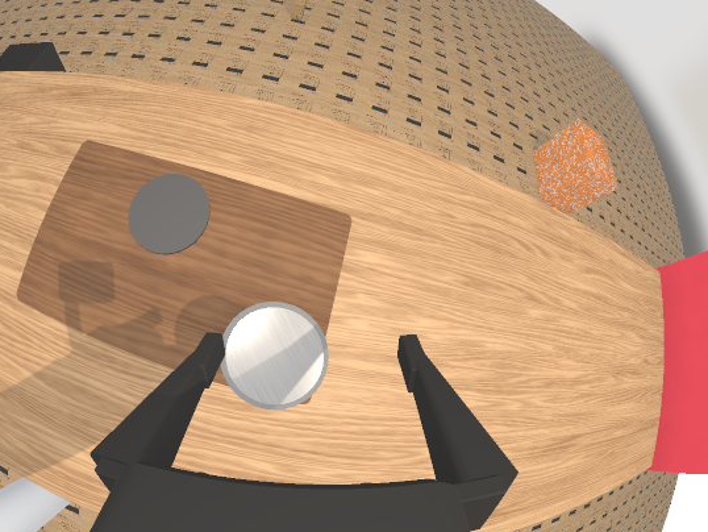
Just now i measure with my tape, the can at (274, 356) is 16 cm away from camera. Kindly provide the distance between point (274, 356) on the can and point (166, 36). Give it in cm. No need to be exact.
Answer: 153 cm.
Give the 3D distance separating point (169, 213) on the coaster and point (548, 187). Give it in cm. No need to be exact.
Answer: 157 cm.
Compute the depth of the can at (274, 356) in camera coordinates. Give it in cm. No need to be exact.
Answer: 16 cm.
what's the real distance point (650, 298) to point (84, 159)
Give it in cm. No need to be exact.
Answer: 99 cm.
